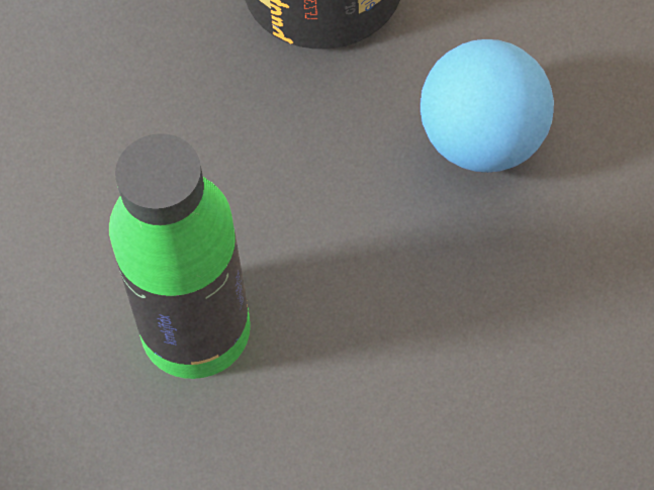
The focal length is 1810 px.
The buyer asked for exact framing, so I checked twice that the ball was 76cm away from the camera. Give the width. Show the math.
Distance from the camera ≈ 76.0 cm (your figure)
Opposite edges: (428, 76), (546, 135)
Size in the image = √((546 - 428)² + (135 - 76)²) = 132 px
Real size = distance from the camera × size in the image / focal length = 76.0 × 132 / 1810 = 5.5 cm
